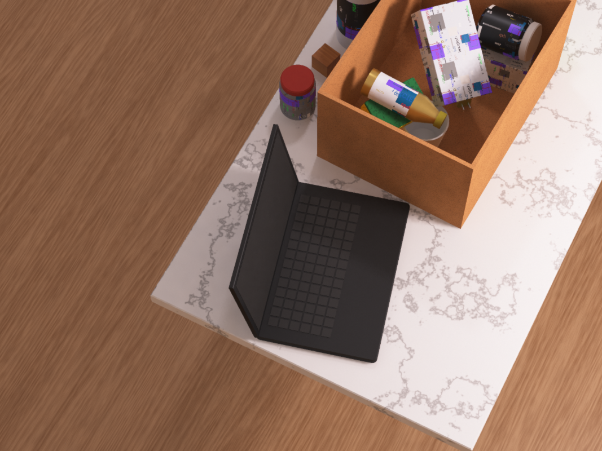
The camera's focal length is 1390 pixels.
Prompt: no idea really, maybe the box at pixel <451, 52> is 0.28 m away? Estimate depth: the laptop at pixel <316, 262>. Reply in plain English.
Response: The distance between the lens and the laptop at pixel <316, 262> is 2.46 m.

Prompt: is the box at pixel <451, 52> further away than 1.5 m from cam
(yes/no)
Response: Yes.

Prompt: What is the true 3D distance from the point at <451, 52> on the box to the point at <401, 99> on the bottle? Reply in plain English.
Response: The point at <451, 52> on the box and the point at <401, 99> on the bottle are 0.13 m apart.

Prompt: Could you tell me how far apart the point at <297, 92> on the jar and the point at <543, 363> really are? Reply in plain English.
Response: The Euclidean distance from the point at <297, 92> on the jar to the point at <543, 363> measures 0.93 m.

